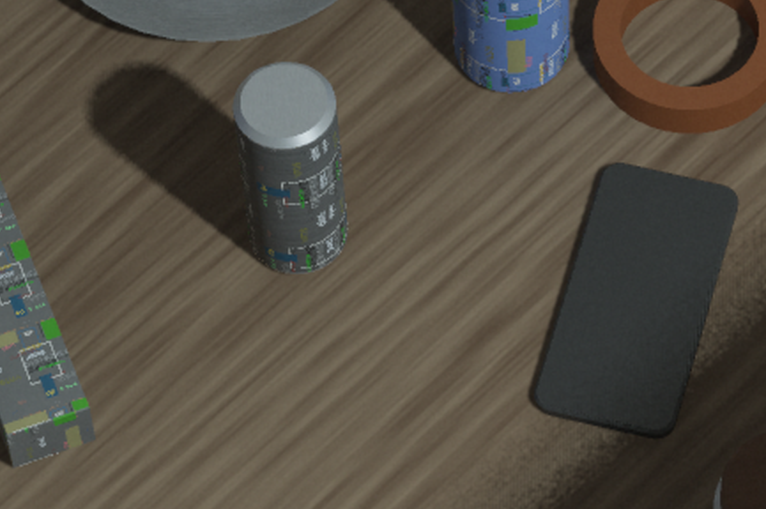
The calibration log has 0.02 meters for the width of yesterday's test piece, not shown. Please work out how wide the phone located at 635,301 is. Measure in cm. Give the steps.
Depth ≈ 248.6 cm
Edges: (568, 280), (705, 320)
Span in pixels = √((705 − 568)² + (320 − 280)²) = 143 px
Focal length ≈ 4690 px
True span = depth × span in pixels / focal length = 248.6 × 143 / 4690 = 7.6 cm
